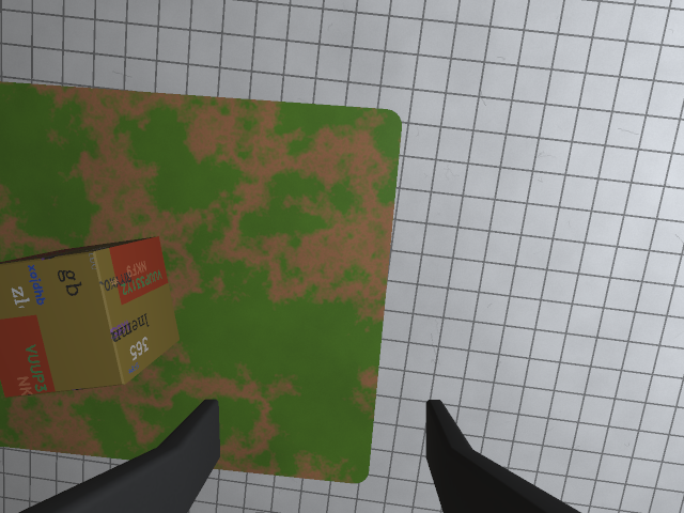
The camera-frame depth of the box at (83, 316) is 212 mm.
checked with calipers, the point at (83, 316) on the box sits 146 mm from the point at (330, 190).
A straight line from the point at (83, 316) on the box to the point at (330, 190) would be 146 mm long.
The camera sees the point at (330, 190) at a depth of 264 mm.
